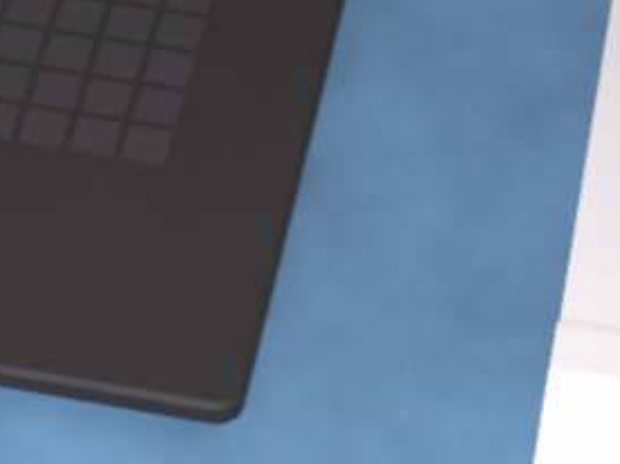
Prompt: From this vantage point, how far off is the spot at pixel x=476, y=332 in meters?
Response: Approx. 1.149 m.

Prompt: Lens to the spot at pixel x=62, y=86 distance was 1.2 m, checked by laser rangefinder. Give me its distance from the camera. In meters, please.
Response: 1.2 m.

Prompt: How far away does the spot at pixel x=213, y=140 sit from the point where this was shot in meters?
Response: Approx. 1.187 m.

